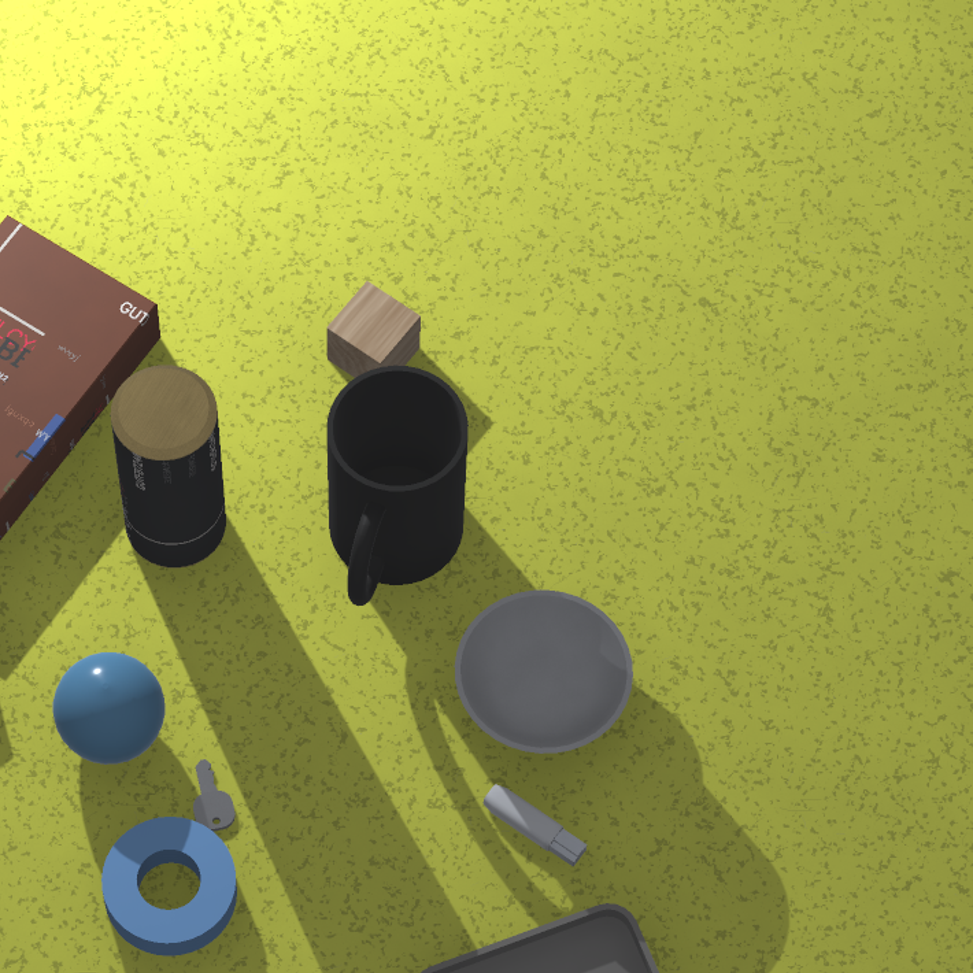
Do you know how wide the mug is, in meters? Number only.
0.07
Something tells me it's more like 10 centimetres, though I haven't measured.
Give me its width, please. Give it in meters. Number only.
0.07
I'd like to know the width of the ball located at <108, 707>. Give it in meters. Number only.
0.05
